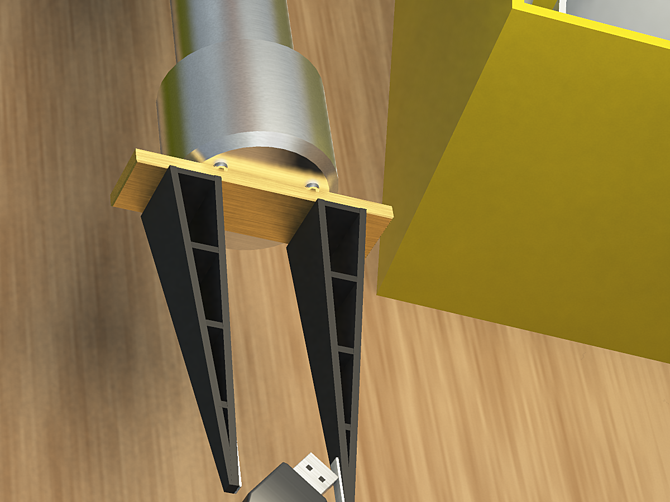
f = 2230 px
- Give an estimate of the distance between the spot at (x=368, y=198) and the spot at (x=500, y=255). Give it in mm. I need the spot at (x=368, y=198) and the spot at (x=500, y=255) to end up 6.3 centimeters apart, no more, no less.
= 82
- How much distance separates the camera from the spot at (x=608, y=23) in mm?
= 979
